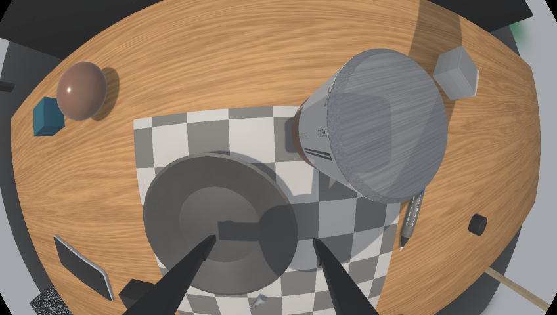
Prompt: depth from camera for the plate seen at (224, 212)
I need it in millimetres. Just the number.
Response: 176

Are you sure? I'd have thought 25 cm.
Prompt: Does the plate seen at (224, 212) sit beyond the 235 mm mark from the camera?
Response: No

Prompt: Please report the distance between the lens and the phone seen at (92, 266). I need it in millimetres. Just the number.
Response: 166

